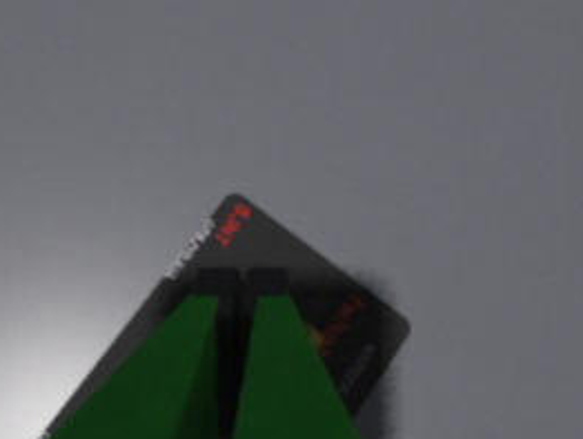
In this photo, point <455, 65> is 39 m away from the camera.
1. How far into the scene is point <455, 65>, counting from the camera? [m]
Roughly 0.248 m. The 39 m figure must have the wrong number or unit.
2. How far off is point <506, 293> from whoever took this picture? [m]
~0.239 m
